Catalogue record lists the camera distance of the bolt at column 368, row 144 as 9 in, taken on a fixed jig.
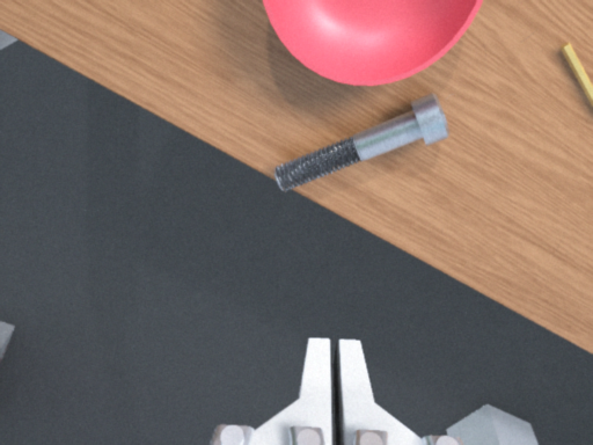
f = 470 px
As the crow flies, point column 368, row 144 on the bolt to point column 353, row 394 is 7 in.
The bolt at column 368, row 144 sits 9 in from the camera.
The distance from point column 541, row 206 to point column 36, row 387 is 53 in.
